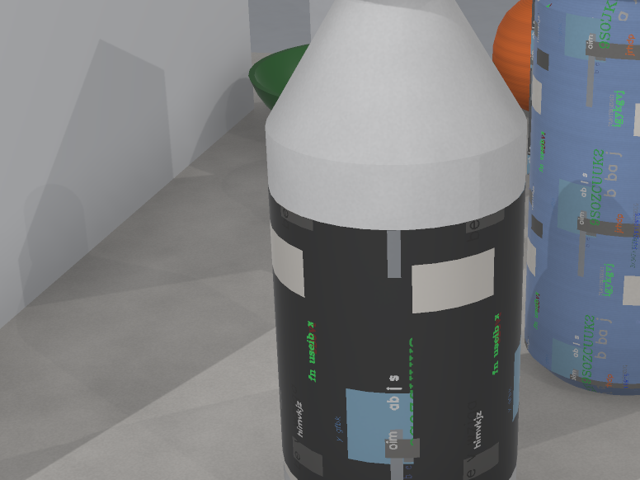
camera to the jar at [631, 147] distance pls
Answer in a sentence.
The depth is 14.3 in.

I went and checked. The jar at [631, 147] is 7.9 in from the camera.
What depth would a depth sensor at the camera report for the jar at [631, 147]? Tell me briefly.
Depth: 7.9 in.

